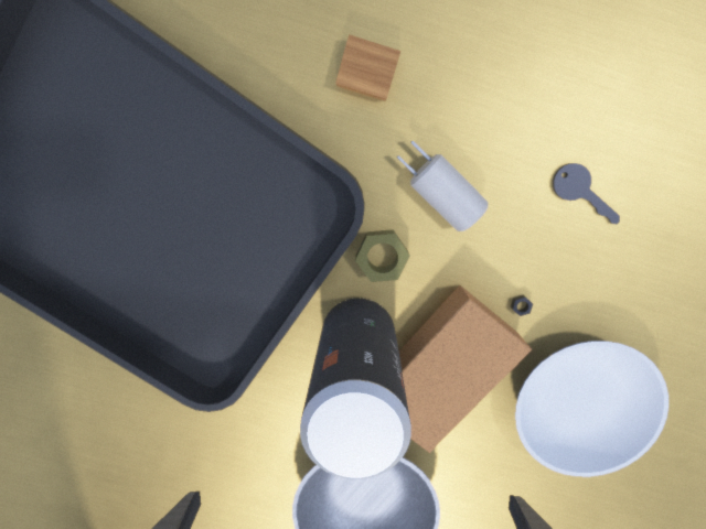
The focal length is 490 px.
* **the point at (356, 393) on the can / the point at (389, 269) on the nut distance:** 12.7 cm.
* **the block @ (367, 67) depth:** 29.9 cm.
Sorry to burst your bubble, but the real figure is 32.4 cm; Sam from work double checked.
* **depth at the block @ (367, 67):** 32.4 cm.
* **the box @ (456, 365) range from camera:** 35.4 cm.
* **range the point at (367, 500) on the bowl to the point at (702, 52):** 42.7 cm.
